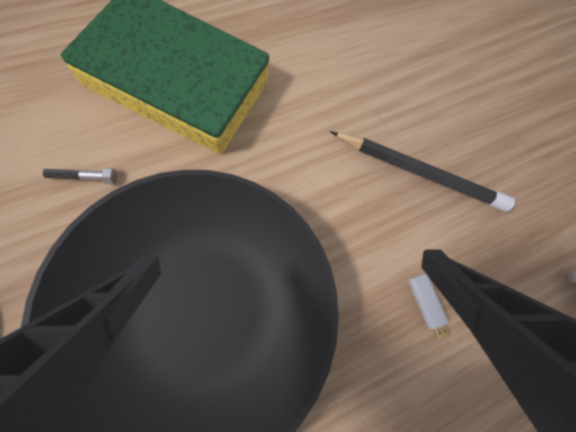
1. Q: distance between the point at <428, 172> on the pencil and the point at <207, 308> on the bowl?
170 millimetres
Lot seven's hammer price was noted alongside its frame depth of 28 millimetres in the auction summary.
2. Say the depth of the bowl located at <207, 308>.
184 millimetres
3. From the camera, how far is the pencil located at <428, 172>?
221 millimetres
